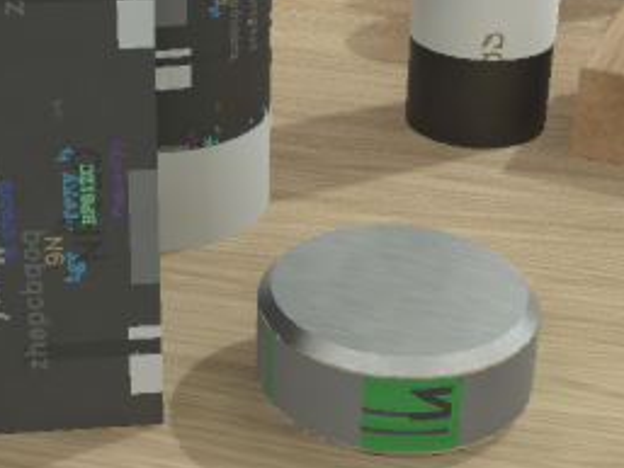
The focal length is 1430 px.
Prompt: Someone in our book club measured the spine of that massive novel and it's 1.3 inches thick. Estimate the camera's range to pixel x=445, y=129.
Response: ~23.8 inches

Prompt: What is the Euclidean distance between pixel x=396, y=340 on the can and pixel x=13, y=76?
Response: ~5.2 inches

